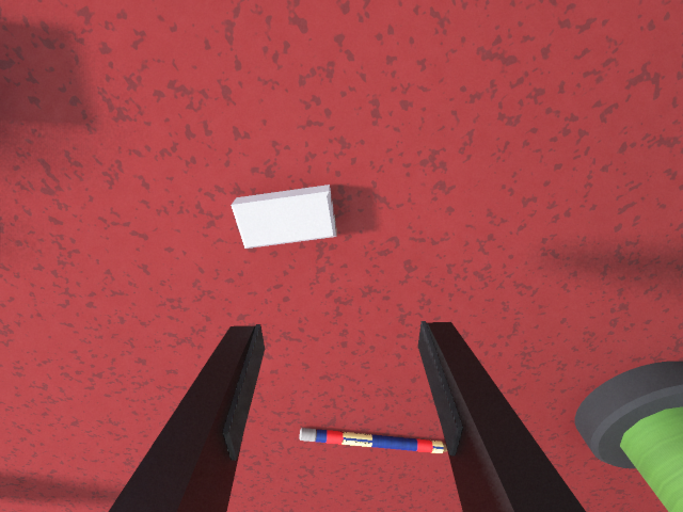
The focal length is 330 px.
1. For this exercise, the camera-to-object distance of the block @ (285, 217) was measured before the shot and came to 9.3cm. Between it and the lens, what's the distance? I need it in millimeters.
93 millimeters
